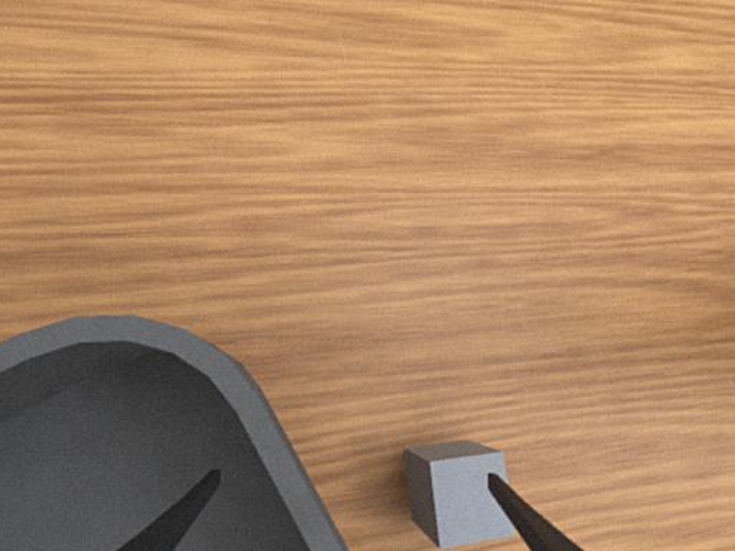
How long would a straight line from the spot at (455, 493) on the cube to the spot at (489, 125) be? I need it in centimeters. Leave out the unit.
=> 18.8
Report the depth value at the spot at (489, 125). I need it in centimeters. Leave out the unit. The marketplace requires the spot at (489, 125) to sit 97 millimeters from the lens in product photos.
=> 23.8
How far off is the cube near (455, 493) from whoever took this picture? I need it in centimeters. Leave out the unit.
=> 15.6
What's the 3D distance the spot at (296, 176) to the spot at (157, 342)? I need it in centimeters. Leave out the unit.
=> 11.8
